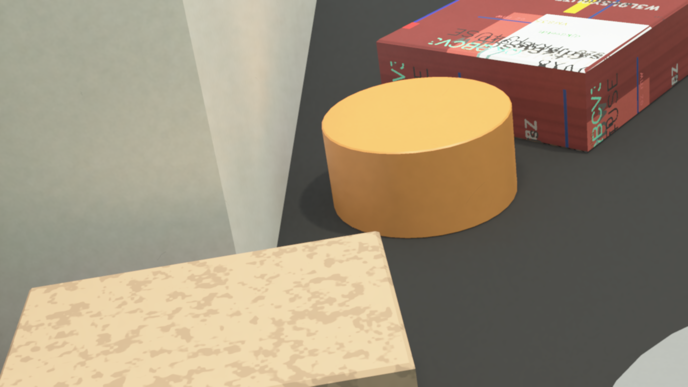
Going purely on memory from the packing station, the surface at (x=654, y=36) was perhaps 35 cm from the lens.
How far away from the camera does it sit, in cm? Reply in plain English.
Depth: 32.6 cm.
